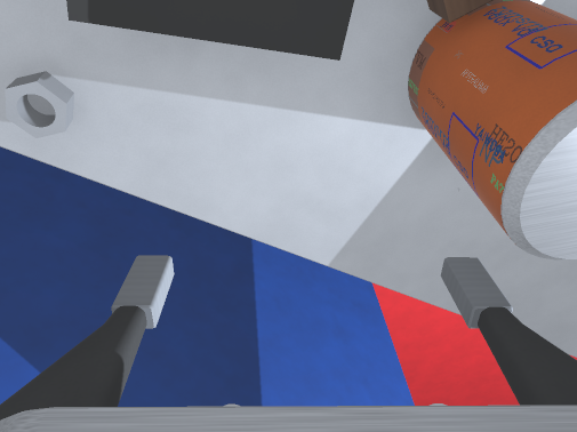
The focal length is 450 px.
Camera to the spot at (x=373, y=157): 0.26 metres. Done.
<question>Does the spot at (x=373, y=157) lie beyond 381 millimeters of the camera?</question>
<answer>no</answer>
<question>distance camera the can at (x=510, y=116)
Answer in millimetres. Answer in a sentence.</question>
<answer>Relative to the camera, the can at (x=510, y=116) sits at a depth of 150 millimeters.</answer>
